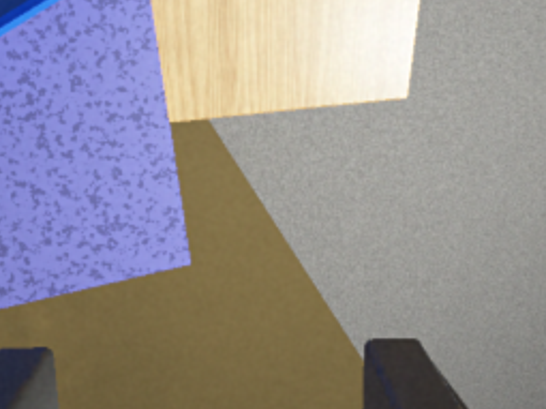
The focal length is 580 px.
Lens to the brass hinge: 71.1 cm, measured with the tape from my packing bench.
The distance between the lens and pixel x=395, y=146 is 152.6 cm.
